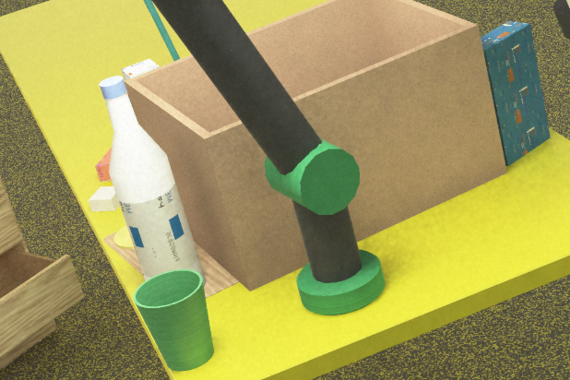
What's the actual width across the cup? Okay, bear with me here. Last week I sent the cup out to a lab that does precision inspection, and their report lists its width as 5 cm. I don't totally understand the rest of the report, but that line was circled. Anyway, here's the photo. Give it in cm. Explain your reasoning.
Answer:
Physical span ≈ 5.0 cm (as stated)
No estimate is needed, so the answer is 5.0 cm.
